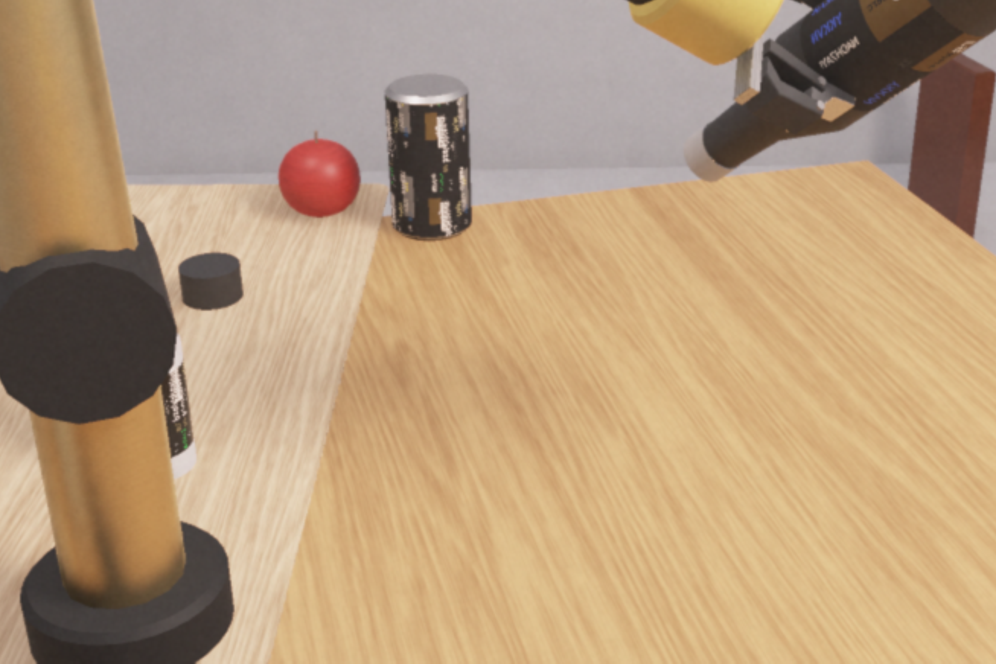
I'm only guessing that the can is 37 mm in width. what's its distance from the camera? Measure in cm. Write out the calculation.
True size ≈ 6.4 cm
Edge pixels: (389, 158), (470, 156)
Size in the image = sqrt((470 - 389)^2 + (158 - 156)^2) = 81 px
Focal length ≈ 1440 px
Depth = focal length * true size / size in the image = 1440 * 6.4 / 81 = 113.8 cm
